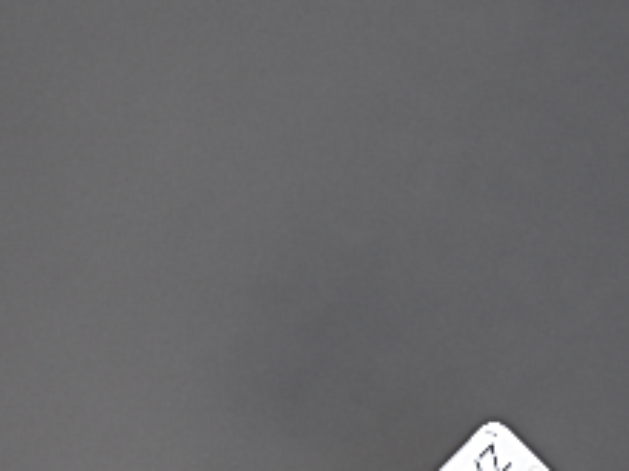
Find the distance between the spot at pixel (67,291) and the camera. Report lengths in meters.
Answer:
0.182 m
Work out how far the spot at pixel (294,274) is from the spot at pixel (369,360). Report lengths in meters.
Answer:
0.023 m
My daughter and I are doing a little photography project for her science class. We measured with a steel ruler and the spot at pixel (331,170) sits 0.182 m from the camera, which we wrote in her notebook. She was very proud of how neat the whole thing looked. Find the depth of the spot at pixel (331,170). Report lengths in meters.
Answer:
0.182 m
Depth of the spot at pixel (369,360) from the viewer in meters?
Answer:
0.172 m
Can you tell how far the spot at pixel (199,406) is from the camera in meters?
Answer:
0.173 m
